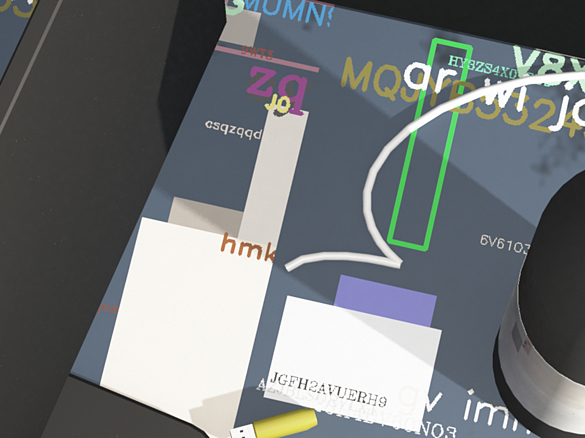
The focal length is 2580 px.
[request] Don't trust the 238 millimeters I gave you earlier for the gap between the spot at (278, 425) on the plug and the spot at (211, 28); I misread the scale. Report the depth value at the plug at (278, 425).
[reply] 1300 millimeters.
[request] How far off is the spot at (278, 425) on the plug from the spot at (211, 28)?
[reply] 207 millimeters.
